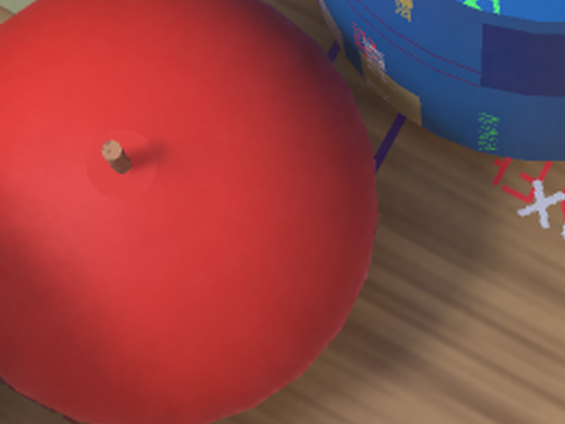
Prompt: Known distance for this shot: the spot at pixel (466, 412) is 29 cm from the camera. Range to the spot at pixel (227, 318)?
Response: around 26 cm

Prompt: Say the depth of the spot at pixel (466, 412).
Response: 29 cm

